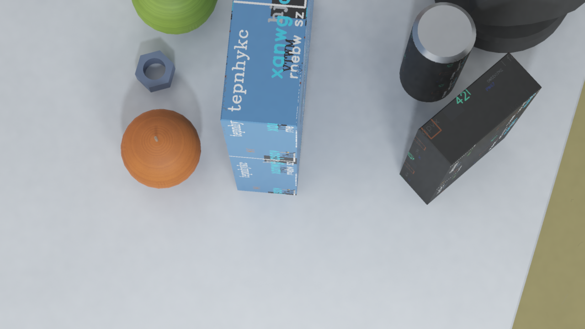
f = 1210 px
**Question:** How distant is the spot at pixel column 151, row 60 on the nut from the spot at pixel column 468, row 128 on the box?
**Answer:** 331 millimeters

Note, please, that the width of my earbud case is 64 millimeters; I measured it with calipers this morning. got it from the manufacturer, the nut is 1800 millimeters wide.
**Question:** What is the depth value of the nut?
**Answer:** 1125 millimeters

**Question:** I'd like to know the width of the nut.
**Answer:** That 1800 millimeters doesn't fit this picture. I'd estimate 37 millimeters.

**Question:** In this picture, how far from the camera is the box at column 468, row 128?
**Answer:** 943 millimeters

